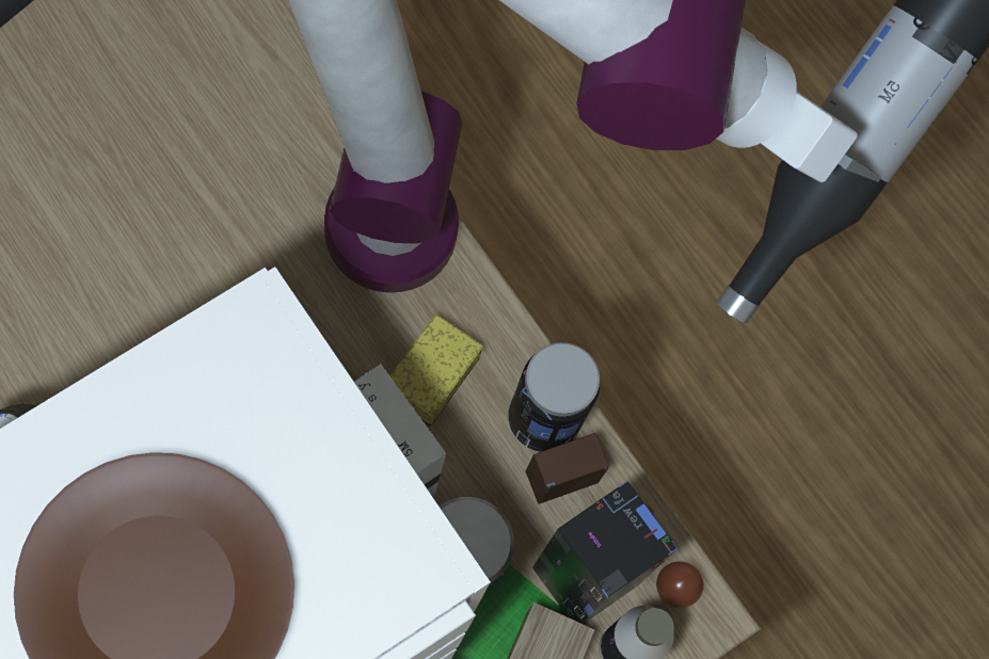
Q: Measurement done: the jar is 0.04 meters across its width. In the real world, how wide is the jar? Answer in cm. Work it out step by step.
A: Actual size ≈ 4.0 cm (from the question)
So the width is 4.0 cm.
